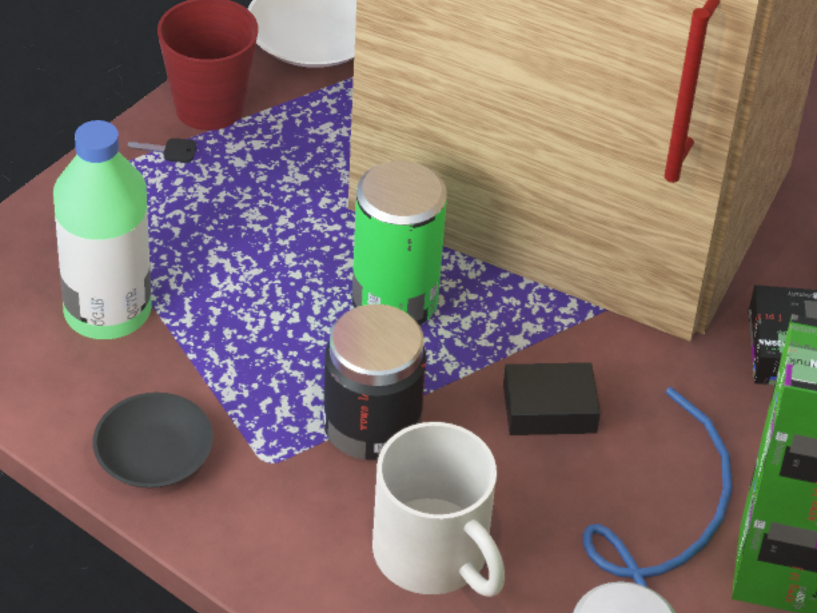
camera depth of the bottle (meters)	1.46
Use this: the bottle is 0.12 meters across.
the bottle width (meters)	0.12
